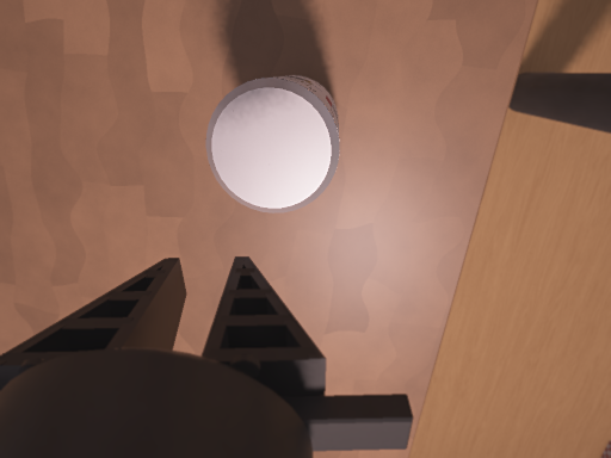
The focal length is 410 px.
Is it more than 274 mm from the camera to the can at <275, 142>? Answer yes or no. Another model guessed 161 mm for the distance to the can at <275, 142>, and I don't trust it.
no
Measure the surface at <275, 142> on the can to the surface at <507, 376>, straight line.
approx. 1323 mm
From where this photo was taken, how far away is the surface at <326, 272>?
approx. 354 mm
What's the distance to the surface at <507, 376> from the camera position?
approx. 1248 mm
